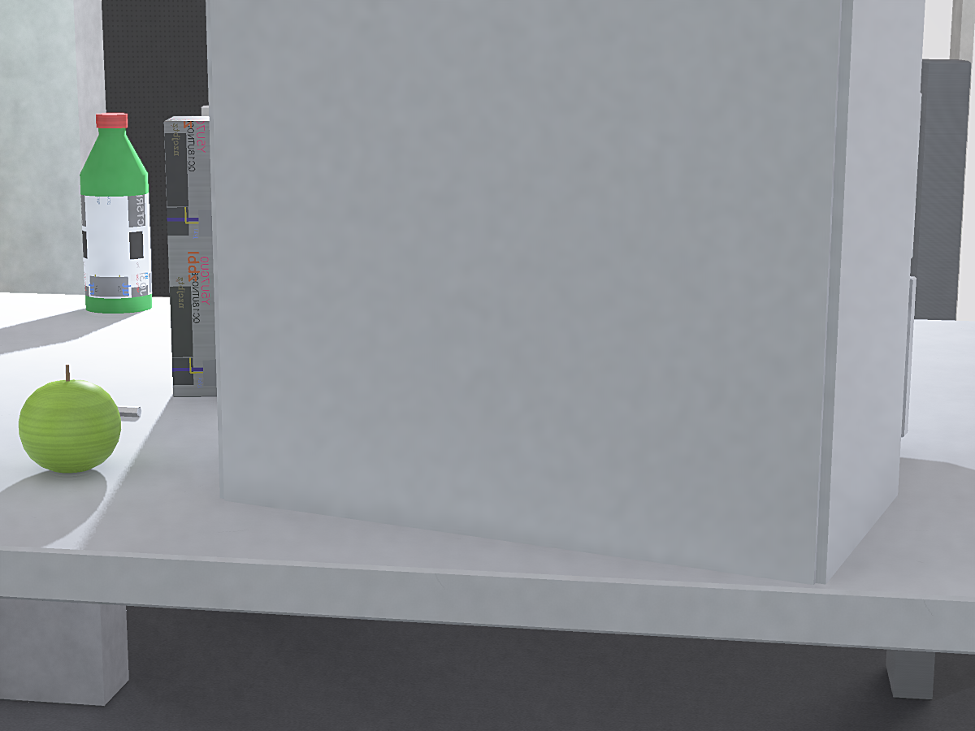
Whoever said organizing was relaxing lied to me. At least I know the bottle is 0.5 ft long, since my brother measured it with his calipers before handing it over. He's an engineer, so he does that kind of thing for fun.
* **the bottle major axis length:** 0.5 ft
